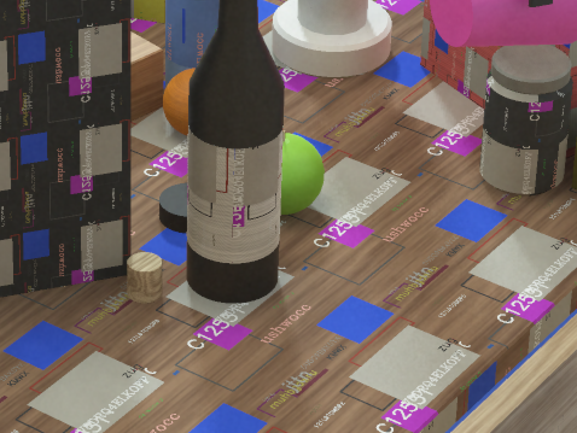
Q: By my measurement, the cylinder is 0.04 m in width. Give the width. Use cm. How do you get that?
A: Actual span ≈ 4.0 cm (as stated)
Answer: 4.0 cm
